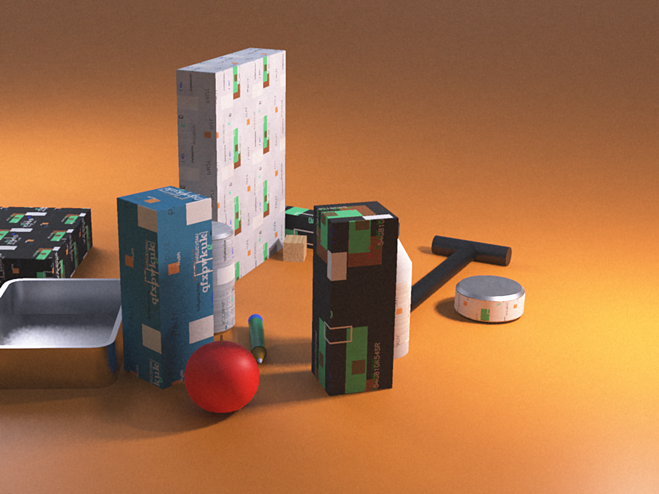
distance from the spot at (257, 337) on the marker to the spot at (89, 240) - 44 centimetres
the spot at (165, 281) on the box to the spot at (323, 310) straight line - 16 centimetres
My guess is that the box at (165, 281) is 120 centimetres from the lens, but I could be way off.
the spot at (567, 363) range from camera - 124 centimetres
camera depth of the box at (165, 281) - 112 centimetres
